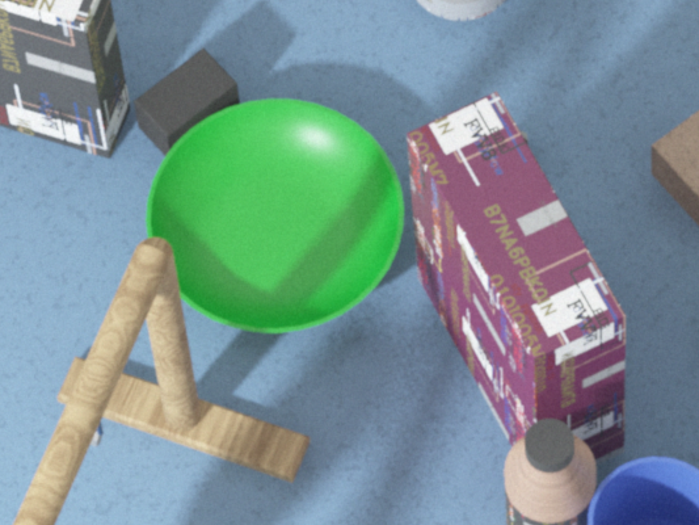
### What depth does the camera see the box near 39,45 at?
3.36 m

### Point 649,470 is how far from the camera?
3.29 m

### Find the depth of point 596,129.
3.48 m

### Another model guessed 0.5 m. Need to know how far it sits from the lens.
3.48 m

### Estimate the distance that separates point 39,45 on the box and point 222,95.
0.15 m

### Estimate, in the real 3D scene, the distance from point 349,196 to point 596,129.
0.17 m

